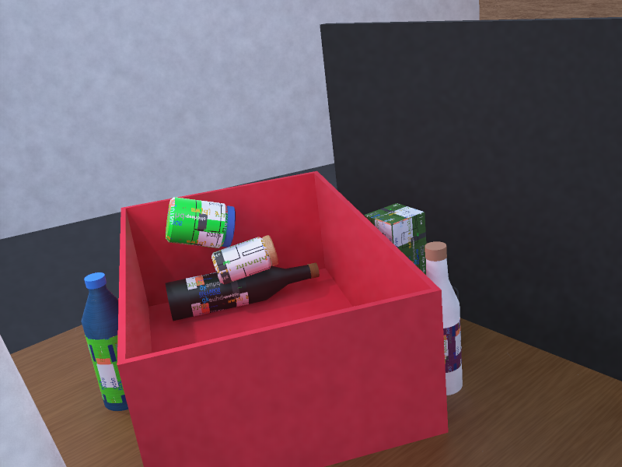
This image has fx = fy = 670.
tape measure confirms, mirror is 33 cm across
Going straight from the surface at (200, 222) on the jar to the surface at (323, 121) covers 351.8 cm.
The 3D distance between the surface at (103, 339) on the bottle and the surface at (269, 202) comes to 48.3 cm.
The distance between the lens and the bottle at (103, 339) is 100.7 cm.
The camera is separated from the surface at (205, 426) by 81.7 cm.
